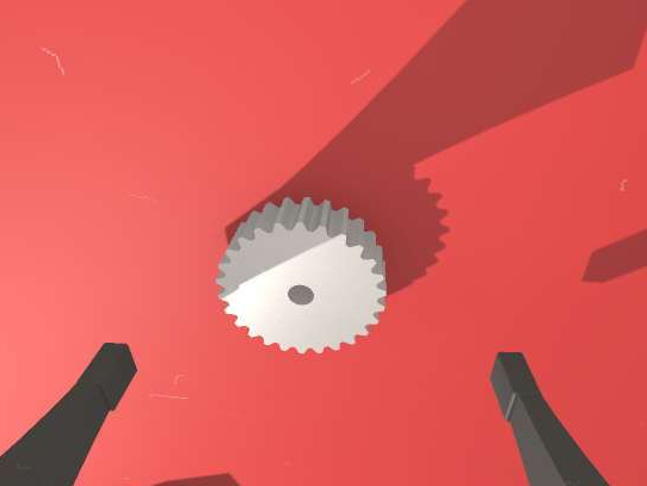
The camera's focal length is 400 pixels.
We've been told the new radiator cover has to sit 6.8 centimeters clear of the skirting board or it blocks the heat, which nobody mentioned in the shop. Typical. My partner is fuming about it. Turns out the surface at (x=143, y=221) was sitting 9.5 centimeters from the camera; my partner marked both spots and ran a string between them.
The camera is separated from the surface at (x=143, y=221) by 9.5 centimeters.
